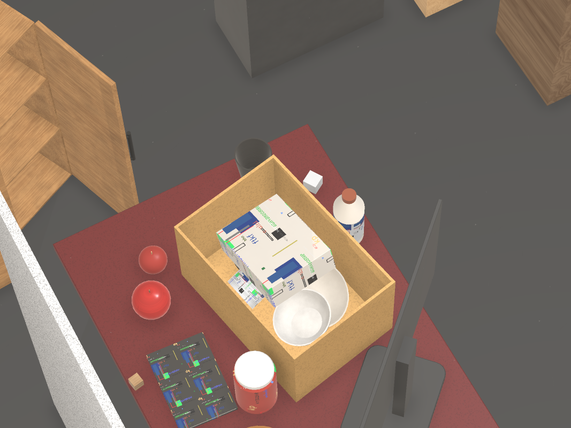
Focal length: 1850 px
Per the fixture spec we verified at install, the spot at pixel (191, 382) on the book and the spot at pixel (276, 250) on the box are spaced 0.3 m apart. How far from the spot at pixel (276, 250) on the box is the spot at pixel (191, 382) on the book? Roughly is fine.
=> I get 0.3 m.
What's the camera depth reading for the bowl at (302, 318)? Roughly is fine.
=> It's 3.4 m away.
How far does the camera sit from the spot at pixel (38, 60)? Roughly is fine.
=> The depth is 4 m.
